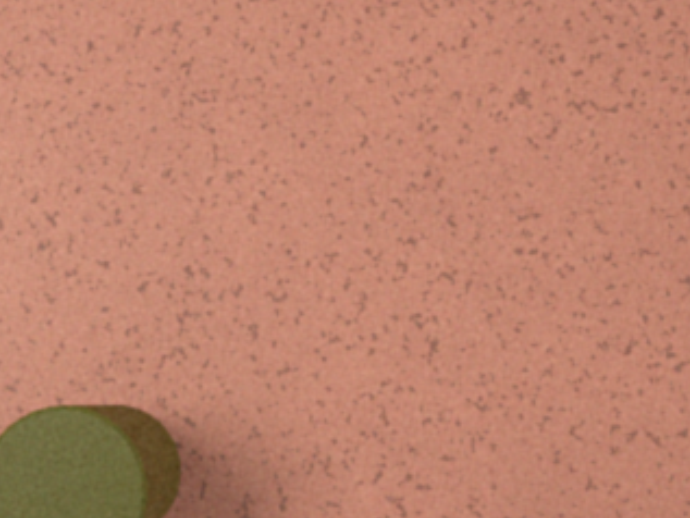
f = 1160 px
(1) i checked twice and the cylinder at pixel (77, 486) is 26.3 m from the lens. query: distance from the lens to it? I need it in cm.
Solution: It looks closer to 26.3cm, so I'd double-check that 26.3 m.
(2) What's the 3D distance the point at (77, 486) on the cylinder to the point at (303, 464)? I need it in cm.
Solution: Approx. 9.8cm.
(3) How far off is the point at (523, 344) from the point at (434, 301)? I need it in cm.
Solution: Approx. 2.9cm.
